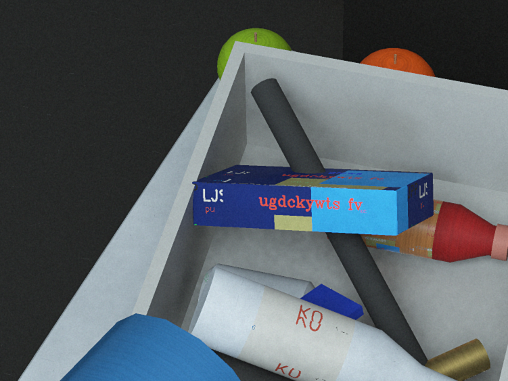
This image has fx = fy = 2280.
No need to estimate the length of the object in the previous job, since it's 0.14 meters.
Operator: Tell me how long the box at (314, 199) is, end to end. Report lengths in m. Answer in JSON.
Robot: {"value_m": 0.2}
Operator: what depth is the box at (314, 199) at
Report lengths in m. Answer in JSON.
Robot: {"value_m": 1.82}
